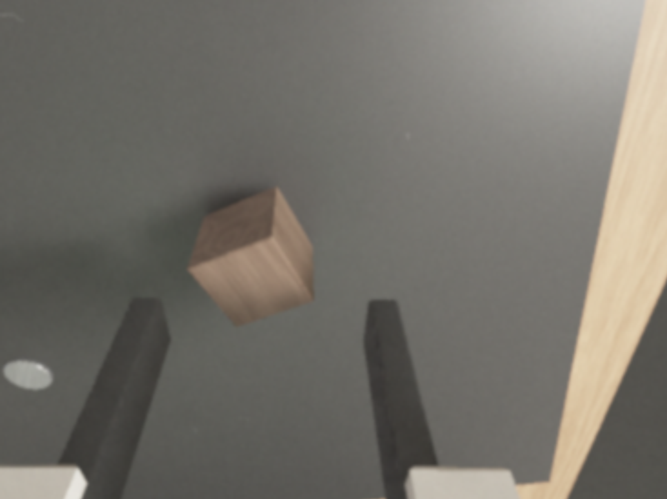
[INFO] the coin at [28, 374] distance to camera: 19.6 cm.
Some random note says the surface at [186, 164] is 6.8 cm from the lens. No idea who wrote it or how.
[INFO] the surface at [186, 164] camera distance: 13.6 cm.
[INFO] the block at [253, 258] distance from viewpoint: 12.6 cm.
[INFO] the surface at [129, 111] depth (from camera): 12.4 cm.
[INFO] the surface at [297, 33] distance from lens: 11.4 cm.
